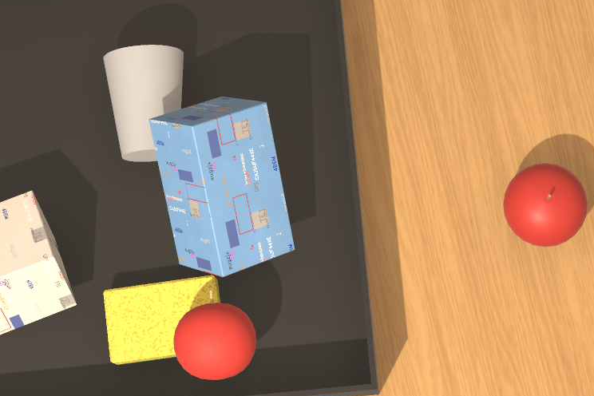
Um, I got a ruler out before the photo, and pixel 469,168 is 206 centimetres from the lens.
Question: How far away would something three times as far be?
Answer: 618 centimetres.

